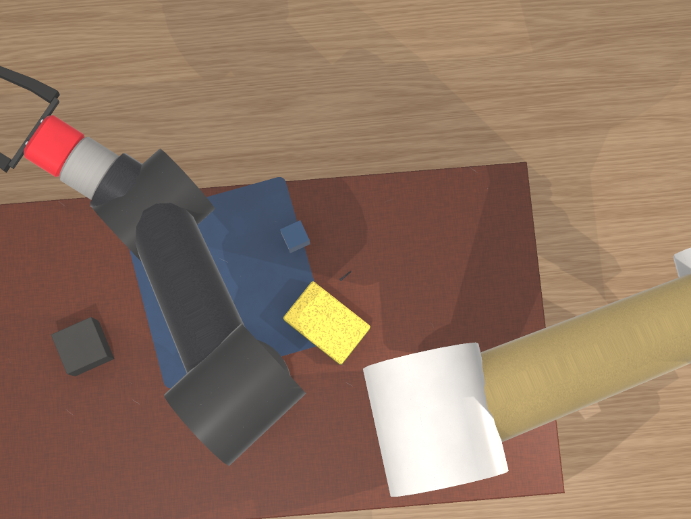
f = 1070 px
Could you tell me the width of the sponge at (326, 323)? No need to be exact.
around 7 cm
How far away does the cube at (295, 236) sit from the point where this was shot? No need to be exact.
around 161 cm
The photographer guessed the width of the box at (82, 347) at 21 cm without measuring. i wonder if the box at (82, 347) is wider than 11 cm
no
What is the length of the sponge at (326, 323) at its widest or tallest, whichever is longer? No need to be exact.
around 11 cm
